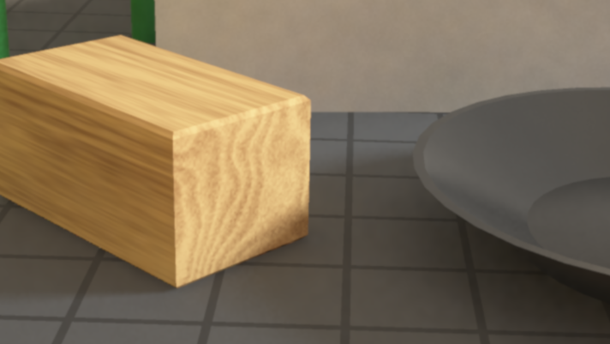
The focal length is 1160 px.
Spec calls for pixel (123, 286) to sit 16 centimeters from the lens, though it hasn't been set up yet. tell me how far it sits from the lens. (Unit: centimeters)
29.6 centimeters
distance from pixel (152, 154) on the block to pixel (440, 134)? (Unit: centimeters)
9.6 centimeters
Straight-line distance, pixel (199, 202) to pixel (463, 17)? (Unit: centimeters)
16.5 centimeters
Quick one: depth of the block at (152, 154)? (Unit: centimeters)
28.6 centimeters
